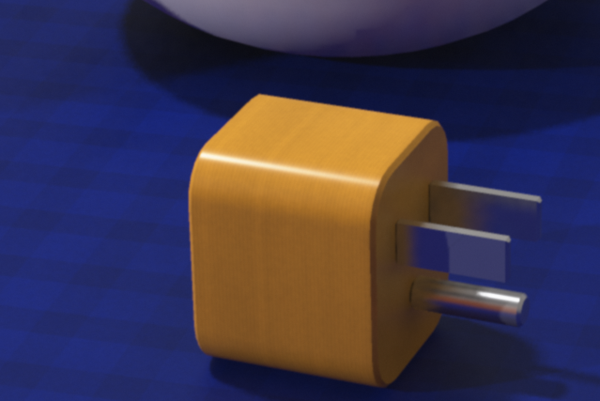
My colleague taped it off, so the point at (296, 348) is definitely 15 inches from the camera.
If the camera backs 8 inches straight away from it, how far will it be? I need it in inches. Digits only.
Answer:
23
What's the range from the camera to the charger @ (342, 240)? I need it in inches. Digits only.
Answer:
14.6
